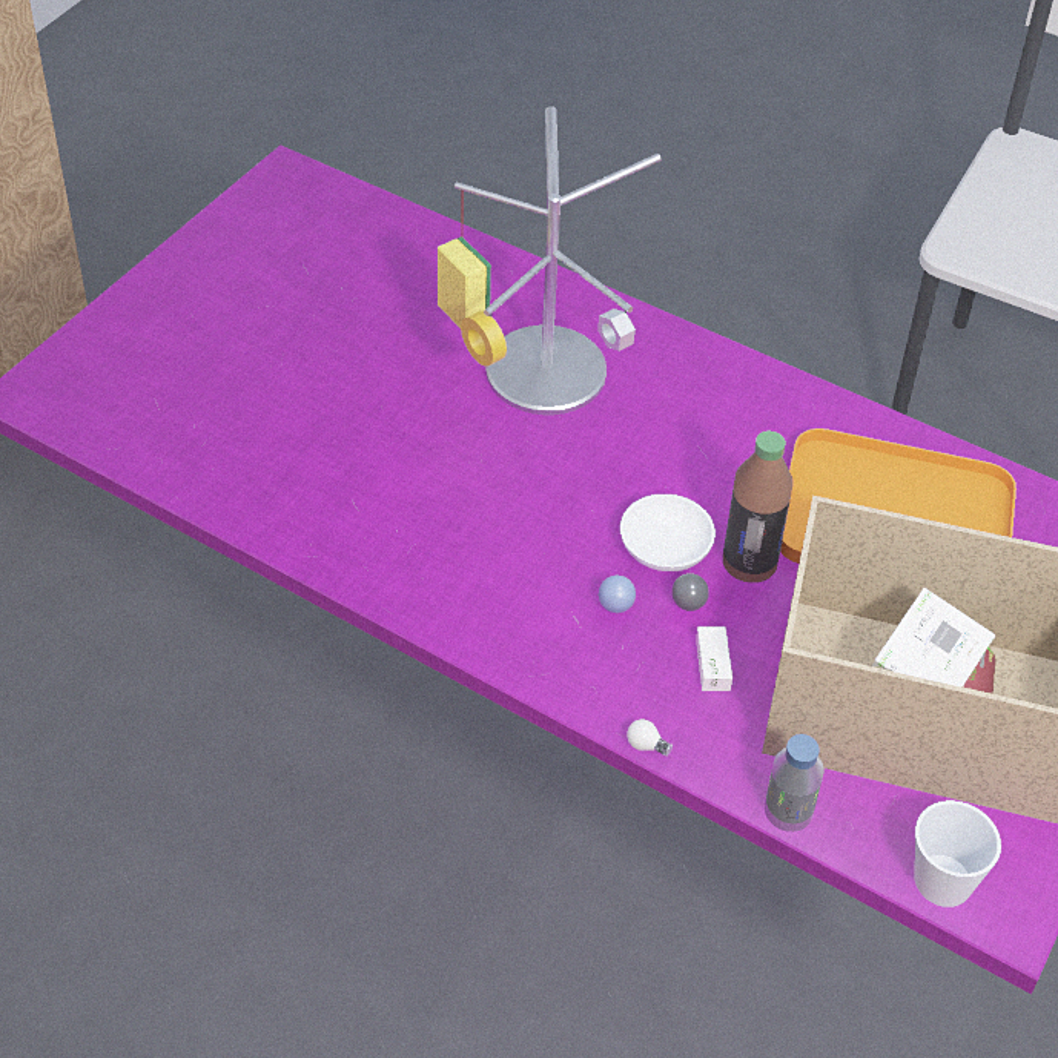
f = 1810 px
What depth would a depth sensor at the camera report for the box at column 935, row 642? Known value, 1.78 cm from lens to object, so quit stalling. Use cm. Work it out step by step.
1.78 cm can't be right, so I'll go by the picture.
True size ≈ 8.0 cm
Endpoints: (899, 627), (969, 673)
Size in pixels = √((969 − 899)² + (673 − 627)²) = 84 px
Depth = focal length × true size / size in pixels = 1810 × 8.0 / 84 = 172.4 cm
